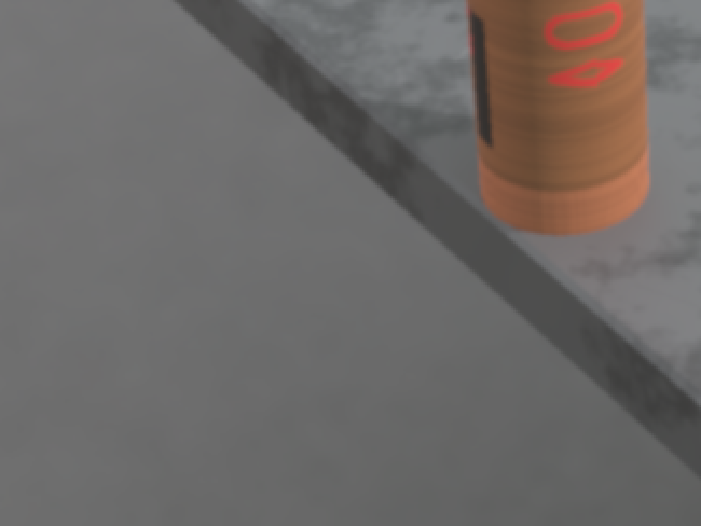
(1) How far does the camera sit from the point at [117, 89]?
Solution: 208.6 centimeters
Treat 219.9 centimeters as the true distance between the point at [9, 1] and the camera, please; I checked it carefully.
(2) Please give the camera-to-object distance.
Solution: 219.9 centimeters
